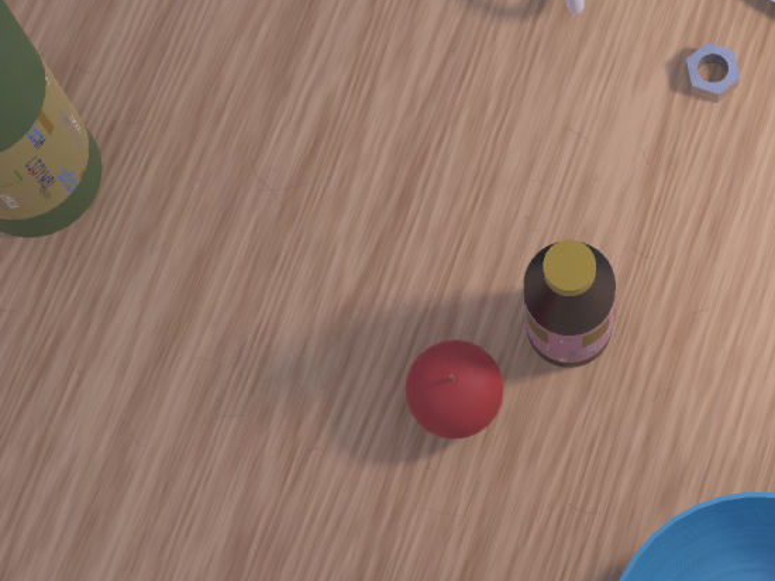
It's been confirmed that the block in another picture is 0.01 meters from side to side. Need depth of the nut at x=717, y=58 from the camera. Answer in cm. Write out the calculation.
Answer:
Real span ≈ 3.7 cm
Opposite edges: (685, 63), (739, 81)
Span in the image = √((739 − 685)² + (81 − 63)²) = 57 px
Focal length ≈ 2080 px
Depth = focal length × real span / span in the image = 2080 × 3.7 / 57 = 135.0 cm
